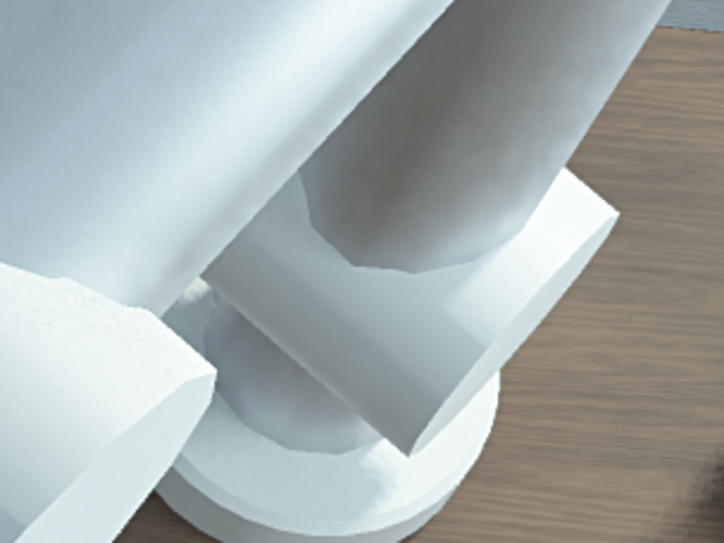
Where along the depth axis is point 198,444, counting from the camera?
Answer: approx. 1174 mm
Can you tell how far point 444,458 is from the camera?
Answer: approx. 1194 mm
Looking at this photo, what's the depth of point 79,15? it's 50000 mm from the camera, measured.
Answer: About 604 mm, going by the photo. Is 50000 mm a typo?
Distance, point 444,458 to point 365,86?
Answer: approx. 562 mm
